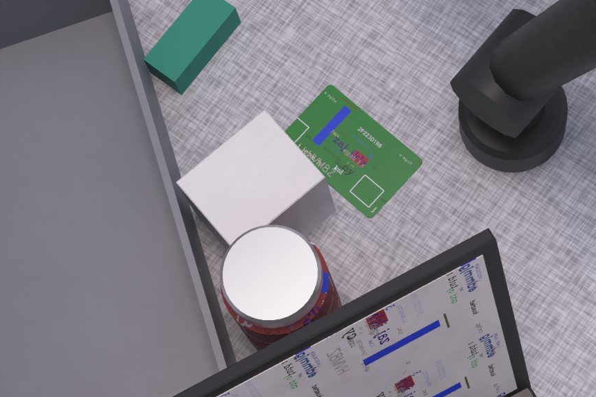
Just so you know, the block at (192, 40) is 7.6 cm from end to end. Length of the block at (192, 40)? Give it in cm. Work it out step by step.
Real span ~ 7.6 cm (as stated)
There's nothing to calculate: the length is 7.6 cm.
